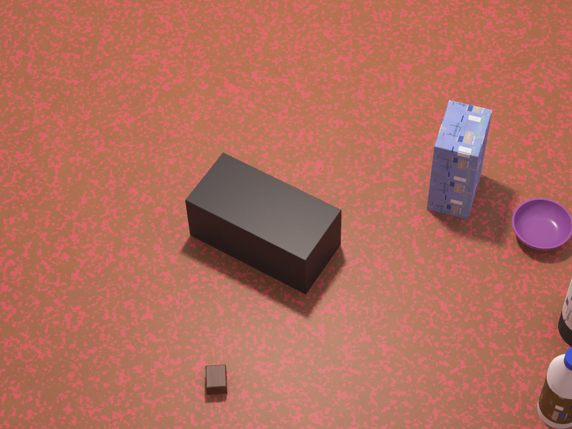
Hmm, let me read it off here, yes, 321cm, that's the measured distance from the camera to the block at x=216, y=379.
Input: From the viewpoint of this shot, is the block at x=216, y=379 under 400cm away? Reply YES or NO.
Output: YES
